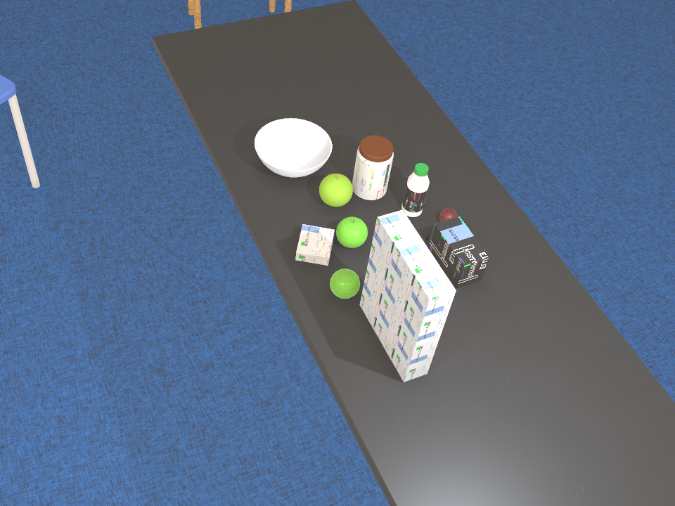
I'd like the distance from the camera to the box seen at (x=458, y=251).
It's 1.66 meters away.

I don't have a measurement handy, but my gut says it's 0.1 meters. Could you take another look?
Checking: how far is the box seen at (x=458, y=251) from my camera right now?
I'd estimate 1.66 meters.

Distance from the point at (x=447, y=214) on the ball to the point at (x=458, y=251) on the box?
Close to 0.15 meters.

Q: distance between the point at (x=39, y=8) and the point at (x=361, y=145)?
Around 2.53 meters, point to point.

